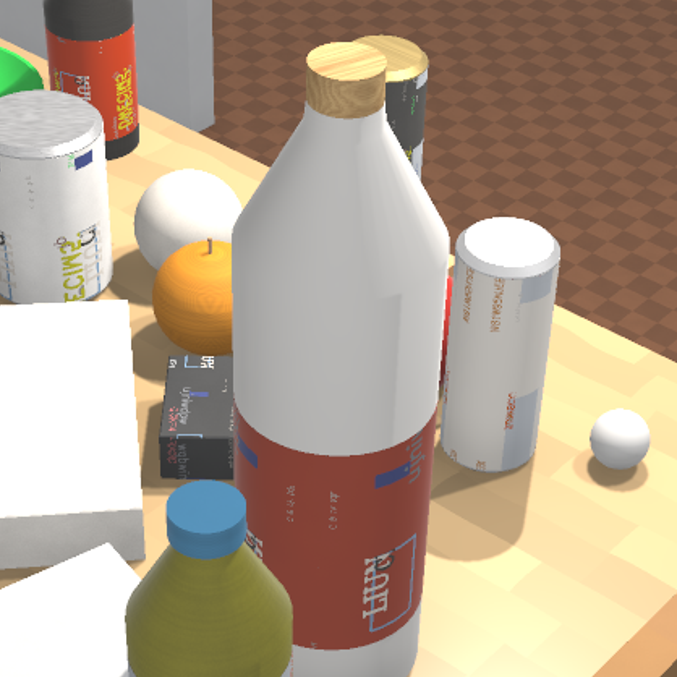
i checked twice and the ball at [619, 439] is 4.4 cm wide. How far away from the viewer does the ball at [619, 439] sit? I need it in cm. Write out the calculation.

True size = 4.4 cm (given)
Edge pixels: (590, 439), (650, 439)
Apparent size = 650 - 590 = 60 px
Focal length ≈ 1810 px
Depth = focal length · true size / apparent size = 1810 · 4.4 / 60 = 132.7 cm
